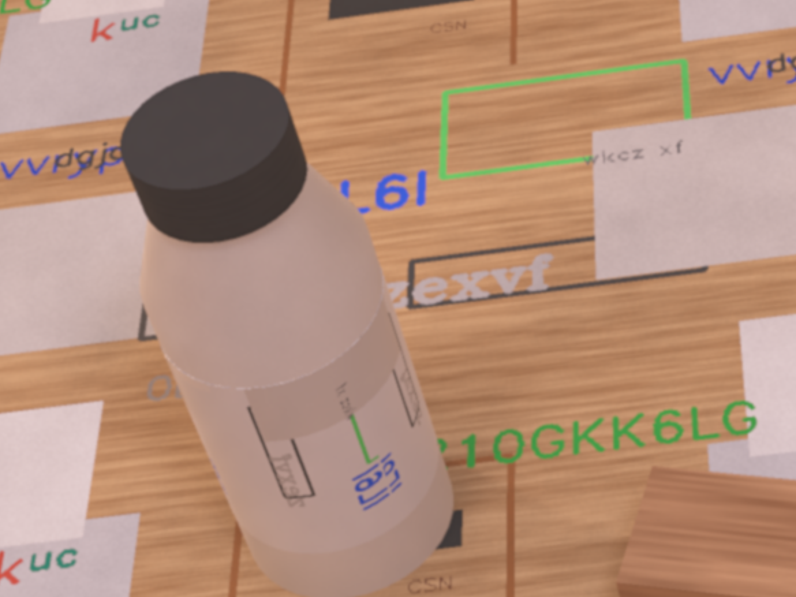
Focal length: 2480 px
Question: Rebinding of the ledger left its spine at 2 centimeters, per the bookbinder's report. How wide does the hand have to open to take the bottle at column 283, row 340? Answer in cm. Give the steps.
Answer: Distance from the camera: about 45.5 cm
Opposite edges: (171, 371), (390, 298)
Span in the image = sqrt((390 - 171)^2 + (371 - 298)^2) = 231 px
Actual span = distance from the camera * span in the image / focal length = 45.5 * 231 / 2480 = 4.2 cm
